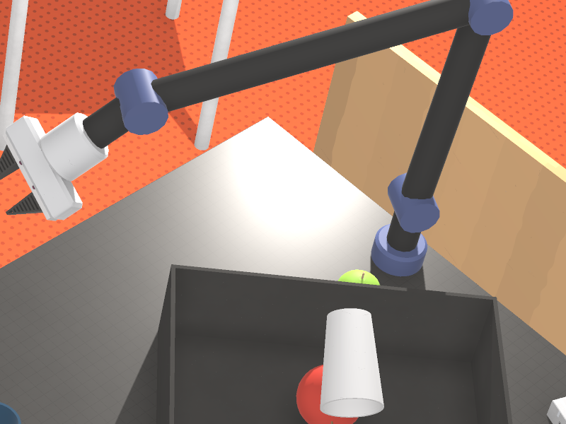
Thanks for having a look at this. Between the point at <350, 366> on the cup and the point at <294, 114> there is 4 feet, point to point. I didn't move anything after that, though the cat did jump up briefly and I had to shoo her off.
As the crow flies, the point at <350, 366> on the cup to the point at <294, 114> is 4 feet.
